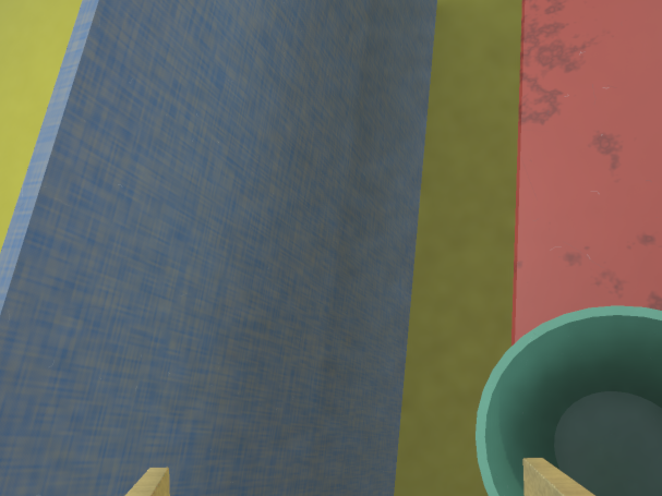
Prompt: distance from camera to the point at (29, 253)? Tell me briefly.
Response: 318 millimeters.

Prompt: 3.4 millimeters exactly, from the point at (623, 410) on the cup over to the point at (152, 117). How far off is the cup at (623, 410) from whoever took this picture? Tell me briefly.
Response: About 255 millimeters.

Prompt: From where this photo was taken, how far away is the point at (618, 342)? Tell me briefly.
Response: It's roughly 197 millimeters from the lens.

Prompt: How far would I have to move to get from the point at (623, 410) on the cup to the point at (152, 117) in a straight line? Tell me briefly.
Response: 3.4 millimeters can't be right. It looks like about 364 millimeters.

